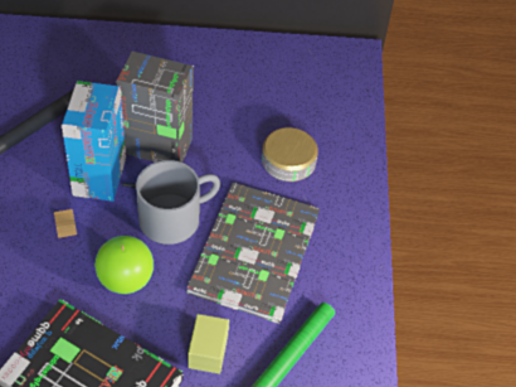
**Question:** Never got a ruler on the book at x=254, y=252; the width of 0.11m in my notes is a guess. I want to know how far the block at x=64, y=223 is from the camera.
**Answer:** 1.38m

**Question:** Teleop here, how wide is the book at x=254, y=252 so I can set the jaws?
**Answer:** 0.13m

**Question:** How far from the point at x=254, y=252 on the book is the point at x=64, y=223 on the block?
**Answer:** 0.28m

